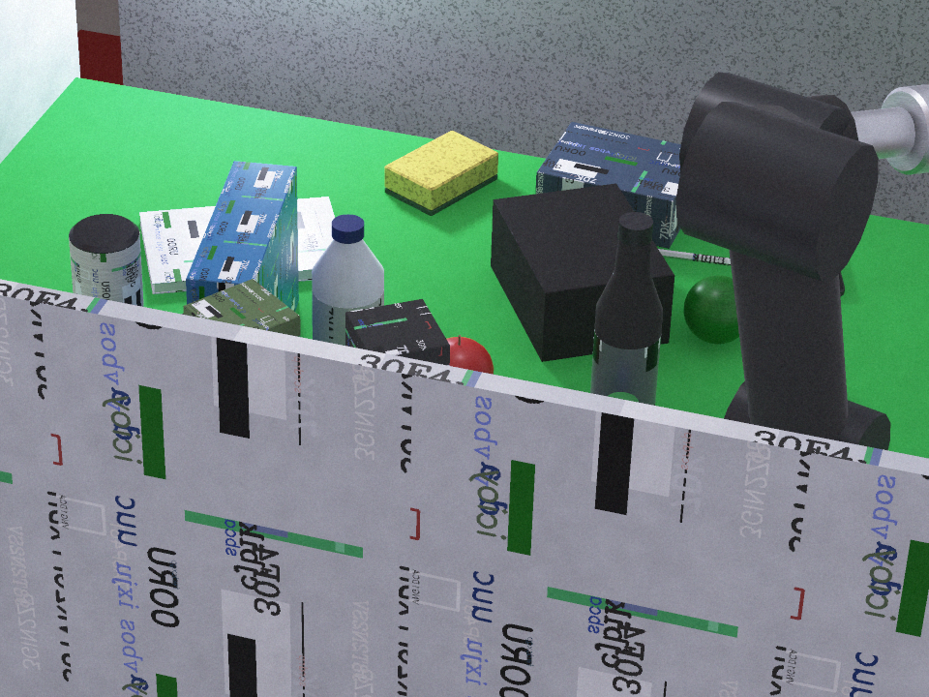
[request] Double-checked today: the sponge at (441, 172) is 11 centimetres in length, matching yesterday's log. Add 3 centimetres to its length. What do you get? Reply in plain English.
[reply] That comes to 14 centimetres.
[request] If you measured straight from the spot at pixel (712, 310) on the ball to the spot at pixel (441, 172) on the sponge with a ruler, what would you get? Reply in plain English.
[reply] I get 36 centimetres.
